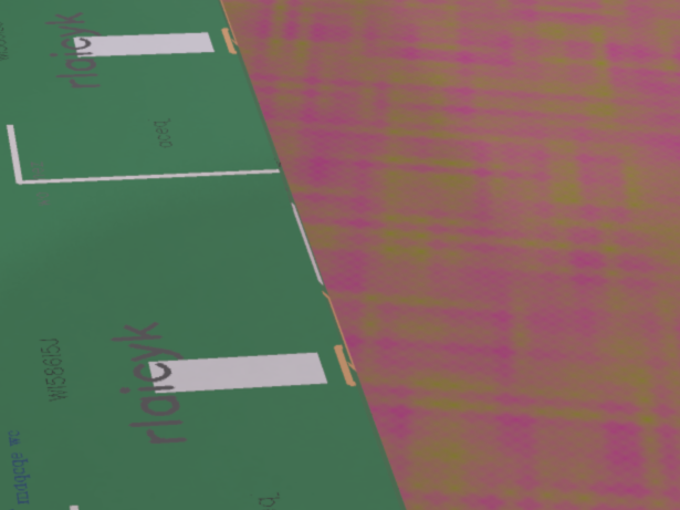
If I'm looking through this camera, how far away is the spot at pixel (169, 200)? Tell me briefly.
Close to 258 millimeters.

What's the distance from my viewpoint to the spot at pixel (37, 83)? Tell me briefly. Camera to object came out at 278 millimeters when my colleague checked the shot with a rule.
278 millimeters.

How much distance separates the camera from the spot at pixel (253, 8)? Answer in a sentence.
The camera is 386 millimeters from the spot at pixel (253, 8).

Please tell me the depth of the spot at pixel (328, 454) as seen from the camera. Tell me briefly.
218 millimeters from the camera.

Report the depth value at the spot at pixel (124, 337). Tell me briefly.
Depth: 232 millimeters.

